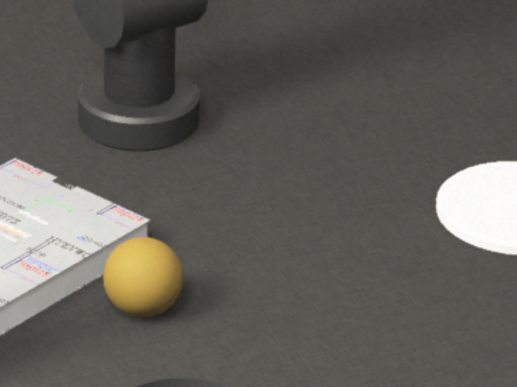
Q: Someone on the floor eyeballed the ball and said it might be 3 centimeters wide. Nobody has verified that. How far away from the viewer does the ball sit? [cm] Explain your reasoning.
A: Physical span ≈ 6.5 cm
Edges: (104, 276), (182, 276)
Span in the image = 182 - 104 = 78 px
Focal length ≈ 2720 px
Distance = focal length × physical span / span in the image = 2720 × 6.5 / 78 = 226.7 cm
